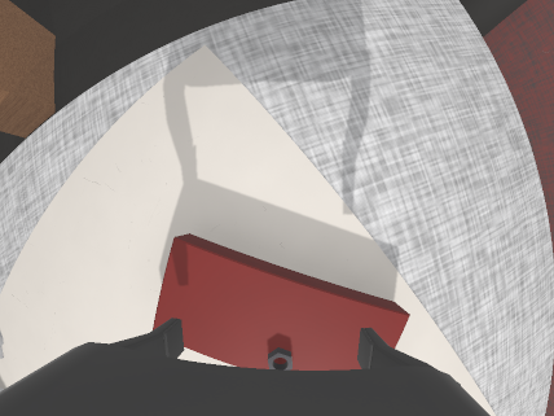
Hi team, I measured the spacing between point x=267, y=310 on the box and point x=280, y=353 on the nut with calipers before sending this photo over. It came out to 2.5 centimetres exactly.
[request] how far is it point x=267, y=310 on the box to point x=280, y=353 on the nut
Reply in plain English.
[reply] The distance from point x=267, y=310 on the box to point x=280, y=353 on the nut is 2.5 centimetres.
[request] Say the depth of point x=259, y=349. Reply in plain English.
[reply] The camera sees point x=259, y=349 at a depth of 14.2 centimetres.
